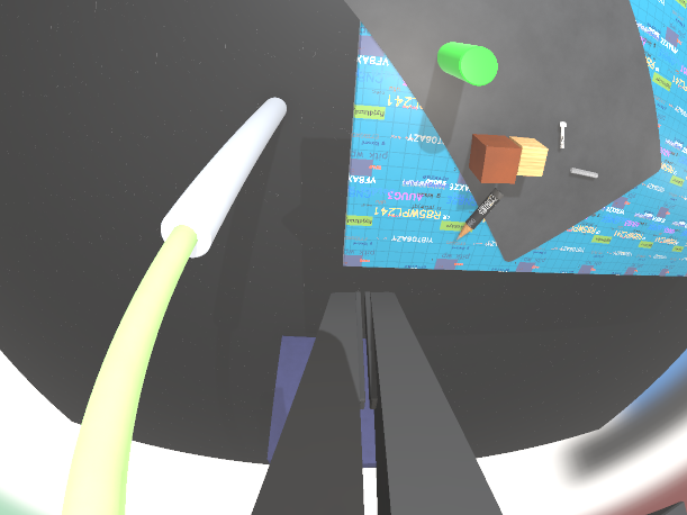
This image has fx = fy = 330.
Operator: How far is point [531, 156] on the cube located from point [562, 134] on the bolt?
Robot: 3.3 inches
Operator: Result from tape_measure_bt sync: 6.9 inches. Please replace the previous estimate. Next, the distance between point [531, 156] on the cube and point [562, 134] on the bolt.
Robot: 6.9 inches
